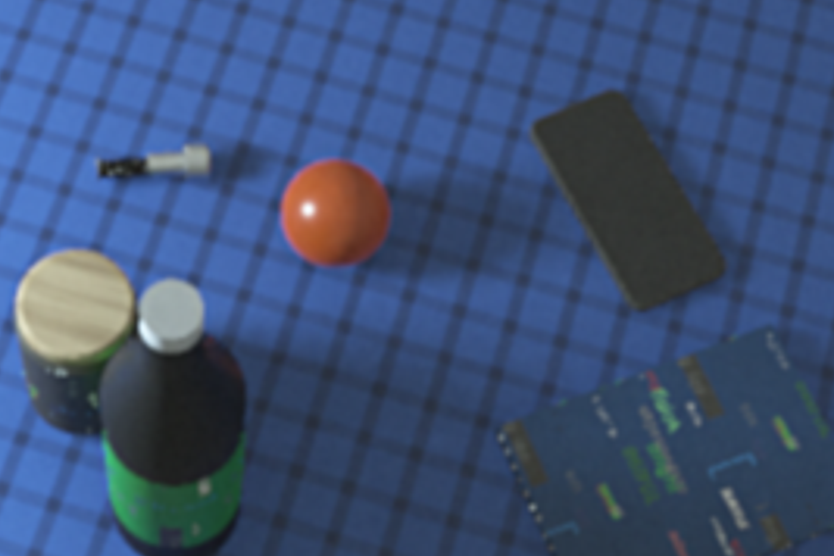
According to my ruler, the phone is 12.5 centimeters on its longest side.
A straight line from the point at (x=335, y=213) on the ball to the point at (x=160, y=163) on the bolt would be 11.2 centimeters long.
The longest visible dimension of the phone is 12.5 centimeters.
